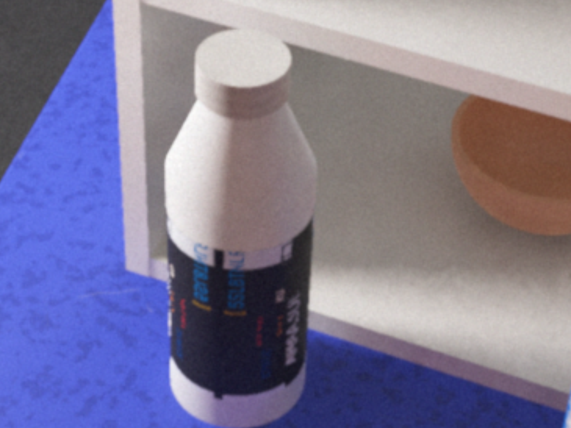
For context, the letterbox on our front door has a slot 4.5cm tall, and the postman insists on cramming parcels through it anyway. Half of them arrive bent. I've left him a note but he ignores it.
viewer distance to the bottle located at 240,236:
50.8cm
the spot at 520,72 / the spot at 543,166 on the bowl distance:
17.1cm
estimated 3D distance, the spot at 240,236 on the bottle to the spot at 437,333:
12.1cm
